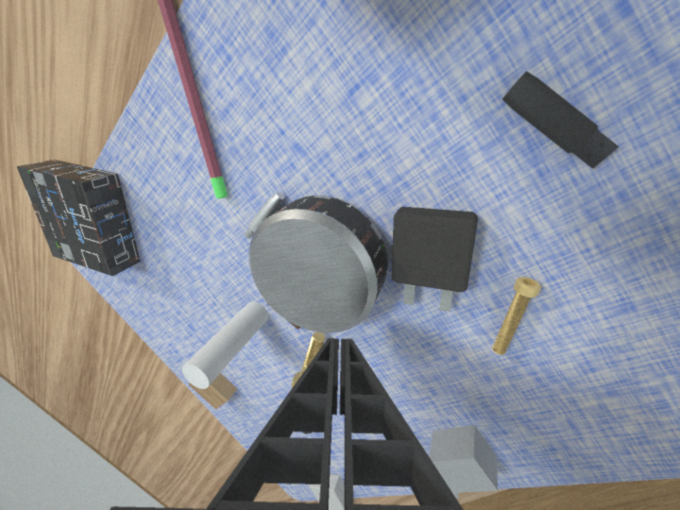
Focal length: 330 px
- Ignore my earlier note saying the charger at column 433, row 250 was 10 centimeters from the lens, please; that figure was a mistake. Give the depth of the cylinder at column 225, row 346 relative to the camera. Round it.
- ~23 centimeters
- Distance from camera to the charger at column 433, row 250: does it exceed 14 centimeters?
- Yes
